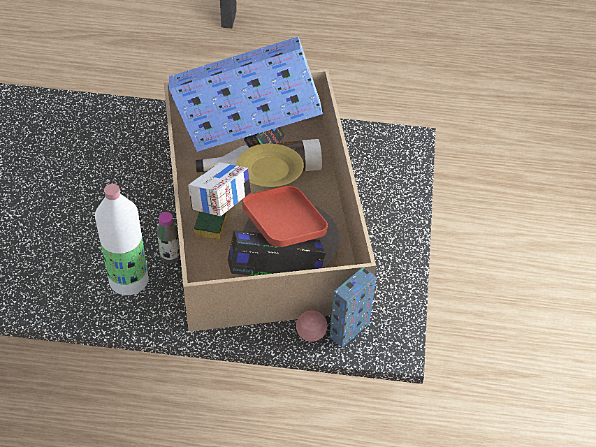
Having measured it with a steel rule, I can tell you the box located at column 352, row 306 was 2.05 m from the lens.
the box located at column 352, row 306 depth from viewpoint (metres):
2.05
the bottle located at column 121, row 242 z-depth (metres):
2.07
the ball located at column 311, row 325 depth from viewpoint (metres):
2.11
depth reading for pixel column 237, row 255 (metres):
2.14
